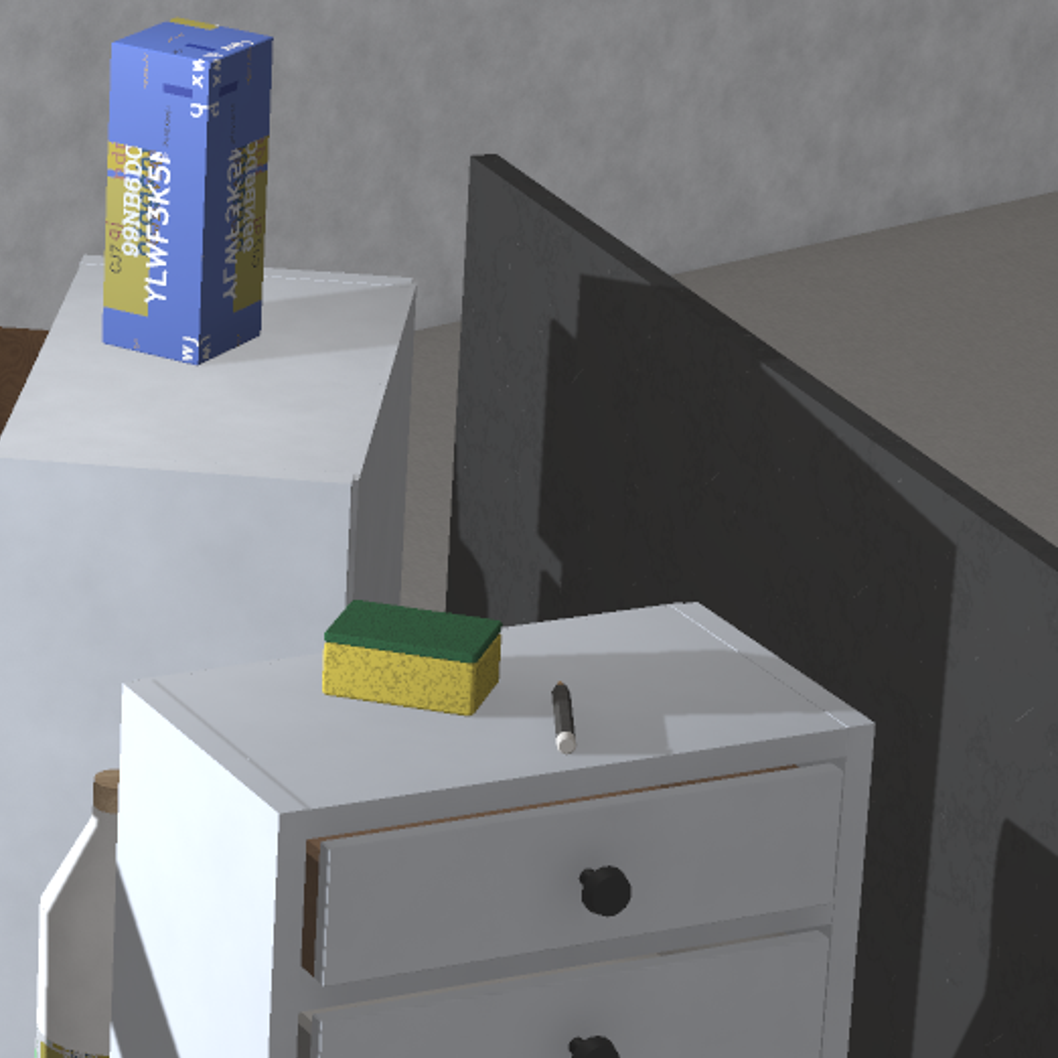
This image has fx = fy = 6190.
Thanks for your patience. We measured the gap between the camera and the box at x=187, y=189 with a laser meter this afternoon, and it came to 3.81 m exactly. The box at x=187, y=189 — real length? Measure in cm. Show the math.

Depth ≈ 381.0 cm (from the question)
Edges: (179, 359), (193, 21)
Size in the image = √((193 - 179)² + (359 - 21)²) = 338 px
Real size = depth · size in the image / focal length = 381.0 · 338 / 6190 = 20.8 cm
